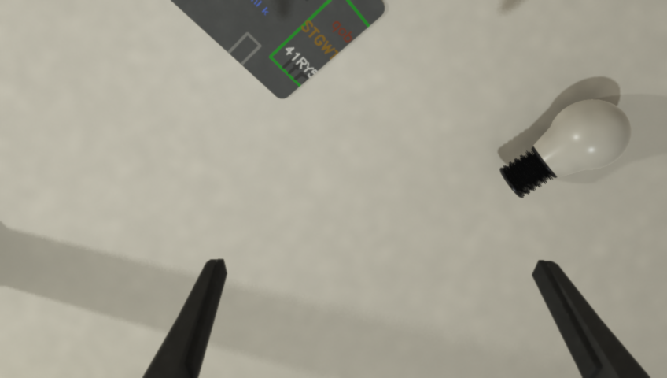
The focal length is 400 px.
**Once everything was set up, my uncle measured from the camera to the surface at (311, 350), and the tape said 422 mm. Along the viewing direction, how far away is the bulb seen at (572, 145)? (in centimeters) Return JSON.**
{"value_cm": 21.2}

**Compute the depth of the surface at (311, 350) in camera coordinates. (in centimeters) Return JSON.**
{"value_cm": 42.2}

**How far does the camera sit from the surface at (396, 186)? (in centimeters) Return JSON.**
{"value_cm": 27}

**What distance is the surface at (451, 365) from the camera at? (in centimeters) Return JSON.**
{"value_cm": 45.3}

